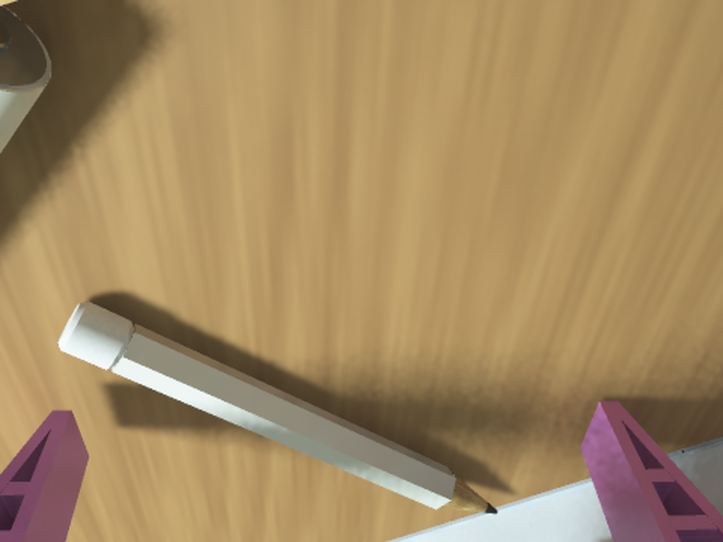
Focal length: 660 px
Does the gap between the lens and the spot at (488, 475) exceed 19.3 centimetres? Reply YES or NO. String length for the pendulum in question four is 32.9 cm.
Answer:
NO
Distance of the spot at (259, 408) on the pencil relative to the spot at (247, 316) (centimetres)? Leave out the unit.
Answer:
1.9
